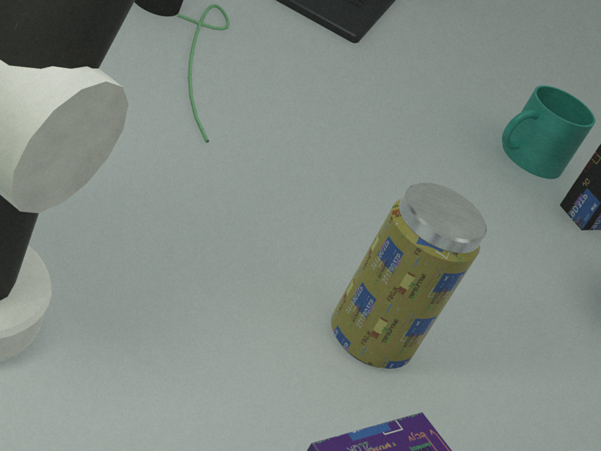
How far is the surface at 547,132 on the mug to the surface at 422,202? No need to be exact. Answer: 0.48 m.
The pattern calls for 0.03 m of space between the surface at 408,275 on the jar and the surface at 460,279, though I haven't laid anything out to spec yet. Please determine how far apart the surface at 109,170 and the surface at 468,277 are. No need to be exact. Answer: 0.38 m.
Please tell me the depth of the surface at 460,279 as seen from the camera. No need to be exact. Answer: 0.93 m.
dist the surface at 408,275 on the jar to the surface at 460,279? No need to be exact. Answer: 0.05 m.
